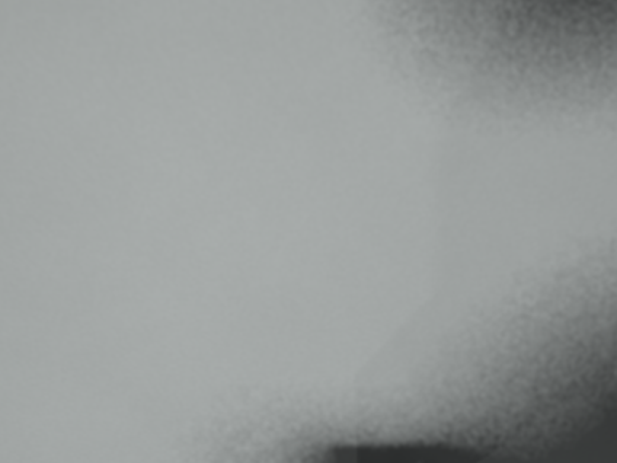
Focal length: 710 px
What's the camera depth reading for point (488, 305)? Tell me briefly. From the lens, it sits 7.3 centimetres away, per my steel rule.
That's 7.3 centimetres.

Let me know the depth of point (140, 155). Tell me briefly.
6.7 centimetres.

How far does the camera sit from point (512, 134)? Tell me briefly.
6.5 centimetres.

